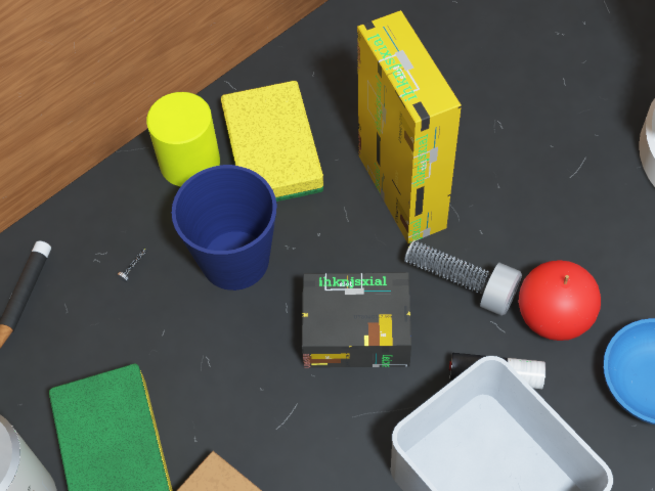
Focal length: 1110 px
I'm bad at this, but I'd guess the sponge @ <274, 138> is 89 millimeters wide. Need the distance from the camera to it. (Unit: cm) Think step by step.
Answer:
True size ≈ 6.9 cm
Opposite edges: (232, 152), (311, 134)
Size in pixels = sqrt((311 - 232)^2 + (152 - 134)^2) = 81 px
Distance from the camera = focal length * true size / size in pixels = 1110 * 6.9 / 81 = 94.6 cm
